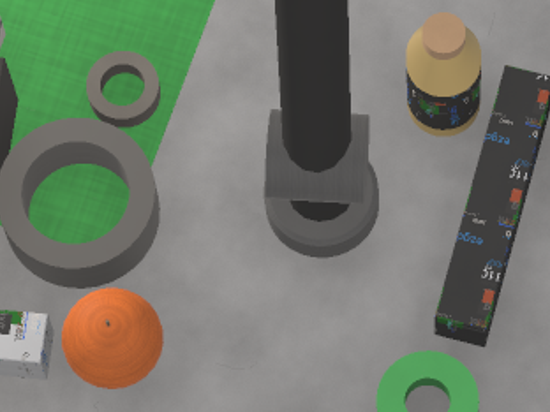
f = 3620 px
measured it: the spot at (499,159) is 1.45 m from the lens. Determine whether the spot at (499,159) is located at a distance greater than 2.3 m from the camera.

nope

